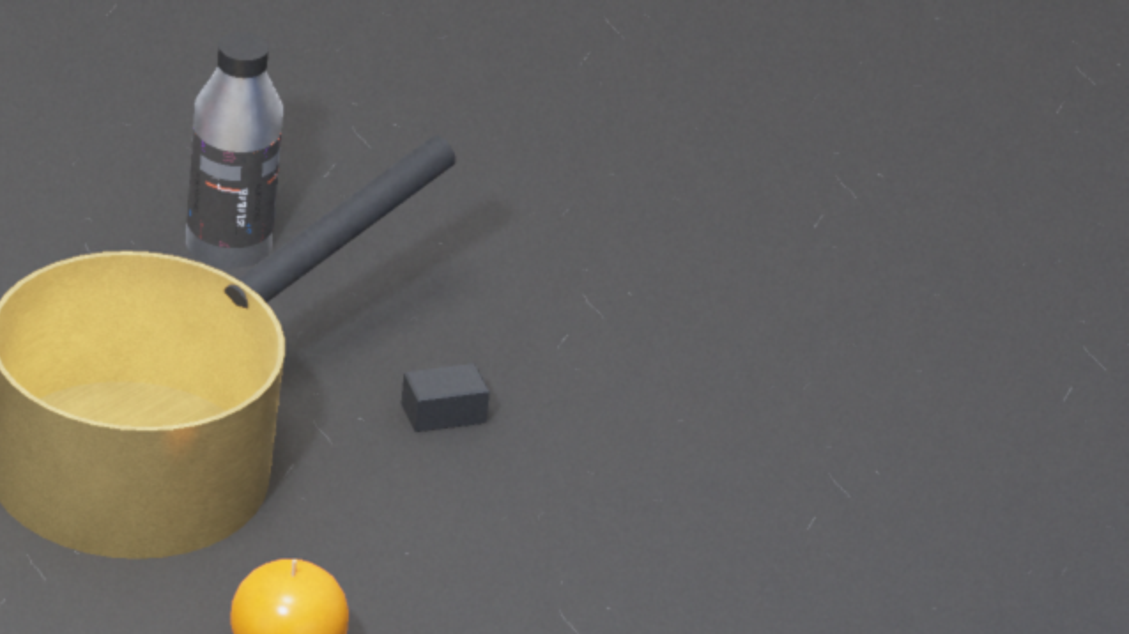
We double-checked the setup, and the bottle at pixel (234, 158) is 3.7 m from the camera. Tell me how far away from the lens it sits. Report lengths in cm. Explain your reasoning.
Distance from the camera ≈ 370.0 cm (as stated)
There's nothing to calculate: the depth is 370.0 cm.
